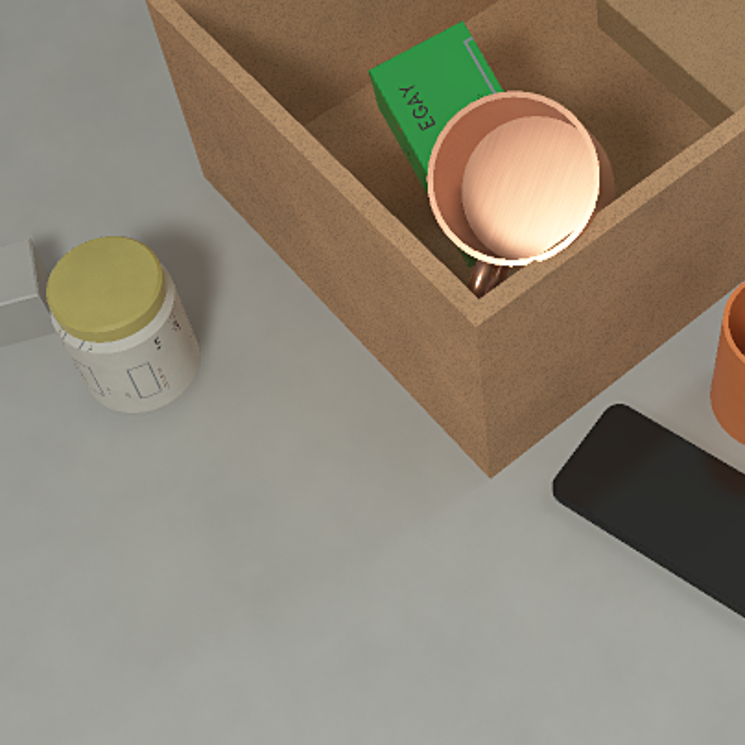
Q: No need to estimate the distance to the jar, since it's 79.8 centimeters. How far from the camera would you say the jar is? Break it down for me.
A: Depth = 79.8 cm (from the question)
So the depth is 79.8 cm.
